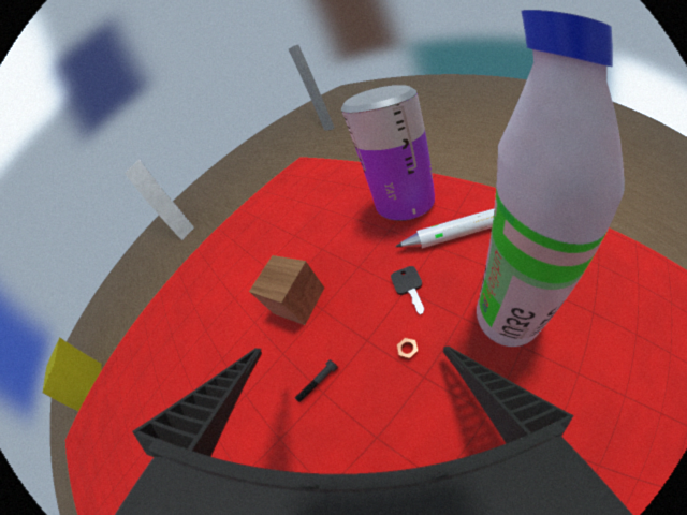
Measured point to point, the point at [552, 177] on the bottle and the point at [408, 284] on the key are 5.7 inches apart.
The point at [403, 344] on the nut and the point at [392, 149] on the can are 5.8 inches apart.
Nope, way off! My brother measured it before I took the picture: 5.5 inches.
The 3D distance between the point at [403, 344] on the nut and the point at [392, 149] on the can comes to 5.5 inches.
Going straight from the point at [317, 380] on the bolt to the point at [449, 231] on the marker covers 5.9 inches.
